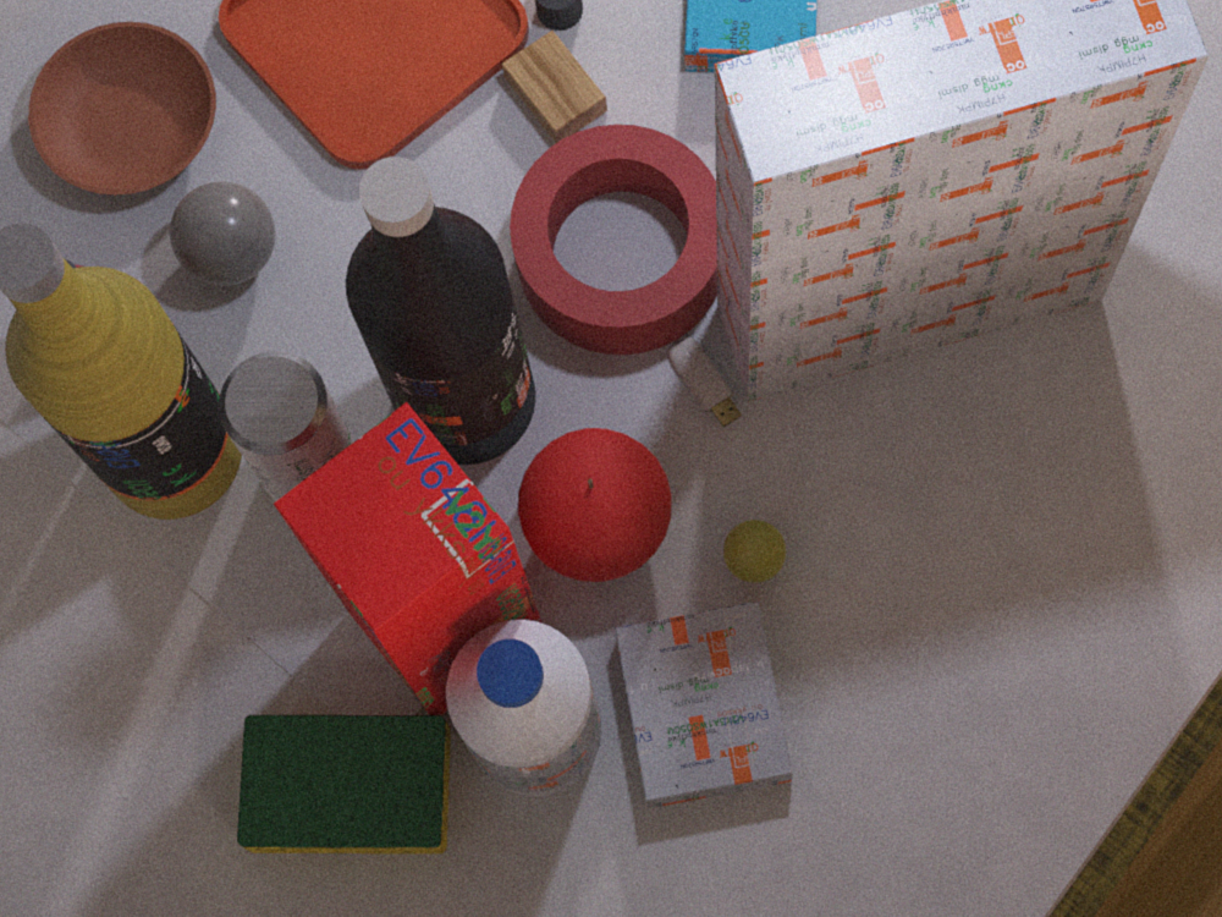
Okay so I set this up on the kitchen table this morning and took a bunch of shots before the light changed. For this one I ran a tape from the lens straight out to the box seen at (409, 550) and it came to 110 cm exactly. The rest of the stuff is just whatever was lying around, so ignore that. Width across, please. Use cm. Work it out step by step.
Depth ≈ 110.0 cm (as stated)
Edges: (350, 614), (489, 505)
Size in pixels = √((489 − 350)² + (614 − 505)²) = 177 px
Focal length ≈ 2460 px
Real size = depth × size in pixels / focal length = 110.0 × 177 / 2460 = 7.9 cm
